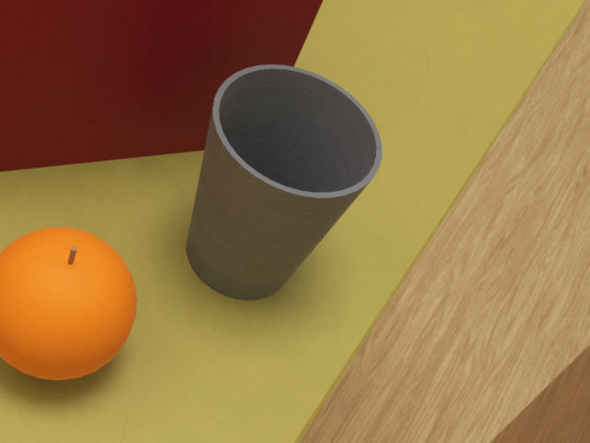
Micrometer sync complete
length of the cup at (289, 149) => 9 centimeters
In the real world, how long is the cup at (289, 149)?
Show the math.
True span ≈ 9.0 cm, as given
There's nothing to calculate: the length is 9.0 cm.
